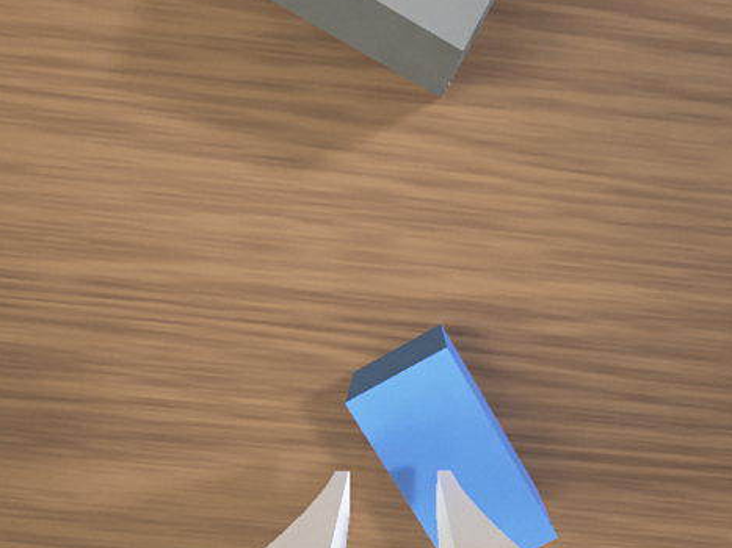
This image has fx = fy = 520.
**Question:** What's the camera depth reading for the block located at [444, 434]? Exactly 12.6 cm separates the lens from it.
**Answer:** 12.6 cm

